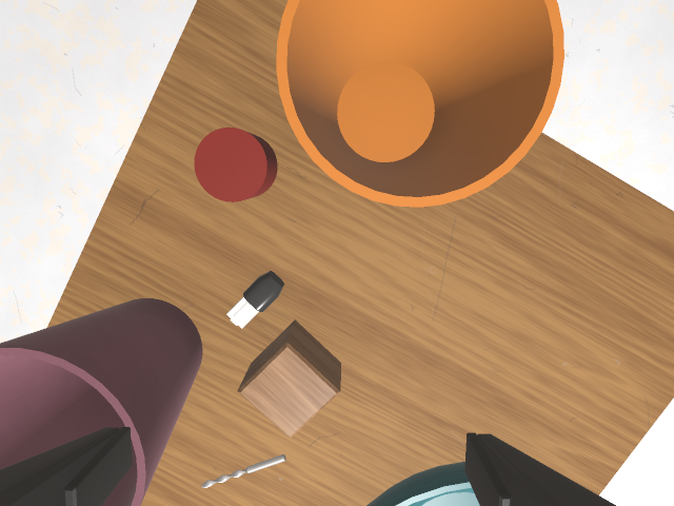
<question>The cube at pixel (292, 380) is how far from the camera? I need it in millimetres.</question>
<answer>About 224 mm.</answer>
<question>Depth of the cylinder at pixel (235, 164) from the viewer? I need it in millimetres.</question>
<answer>About 210 mm.</answer>
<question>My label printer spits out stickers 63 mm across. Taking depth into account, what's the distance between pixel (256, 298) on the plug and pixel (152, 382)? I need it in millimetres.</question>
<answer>About 72 mm.</answer>
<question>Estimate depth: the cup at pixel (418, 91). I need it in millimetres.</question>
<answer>About 229 mm.</answer>
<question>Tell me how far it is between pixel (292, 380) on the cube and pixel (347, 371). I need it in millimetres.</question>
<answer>About 48 mm.</answer>
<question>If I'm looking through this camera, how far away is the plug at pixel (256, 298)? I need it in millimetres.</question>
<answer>About 240 mm.</answer>
